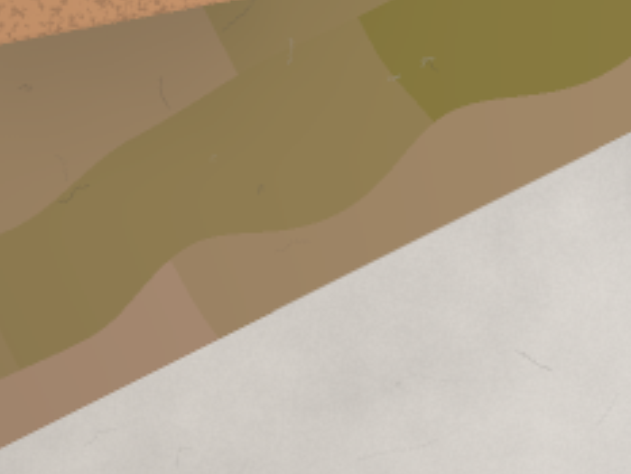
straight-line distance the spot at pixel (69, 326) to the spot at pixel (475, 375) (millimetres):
85
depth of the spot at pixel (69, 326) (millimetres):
267
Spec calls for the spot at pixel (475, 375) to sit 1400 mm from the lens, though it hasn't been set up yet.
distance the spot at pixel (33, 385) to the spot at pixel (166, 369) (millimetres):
28
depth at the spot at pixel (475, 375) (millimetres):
276
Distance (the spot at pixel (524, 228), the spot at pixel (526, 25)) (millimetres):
41
